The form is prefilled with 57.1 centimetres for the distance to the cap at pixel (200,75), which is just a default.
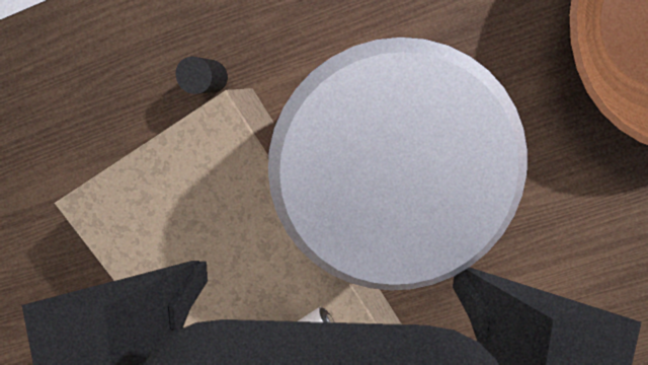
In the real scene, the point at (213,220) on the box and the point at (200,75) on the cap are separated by 6.7 centimetres, point to point.
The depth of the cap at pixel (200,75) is 19.1 centimetres.
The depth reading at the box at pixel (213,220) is 18.1 centimetres.
